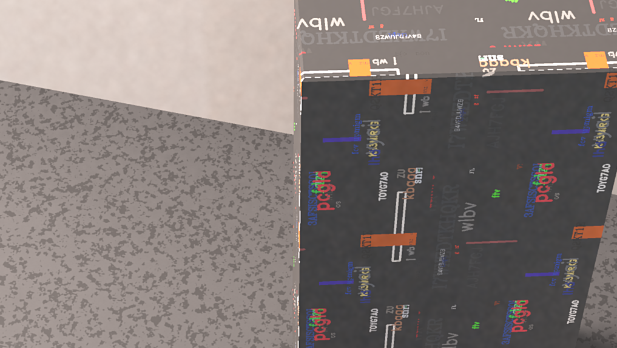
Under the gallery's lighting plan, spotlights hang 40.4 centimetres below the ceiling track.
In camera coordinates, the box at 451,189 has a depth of 45.7 centimetres.
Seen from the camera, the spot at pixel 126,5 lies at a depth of 60.4 centimetres.
